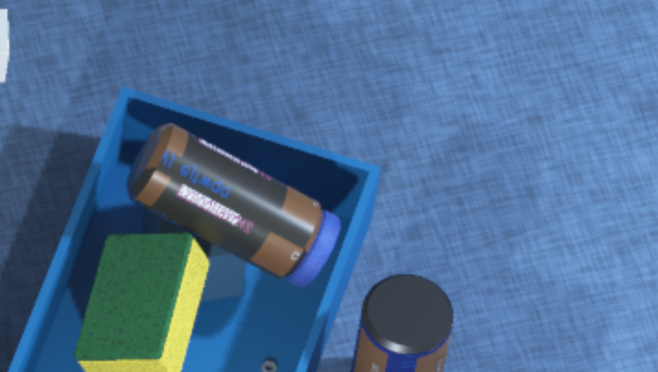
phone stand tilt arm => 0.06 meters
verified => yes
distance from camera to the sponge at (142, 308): 4.06 meters
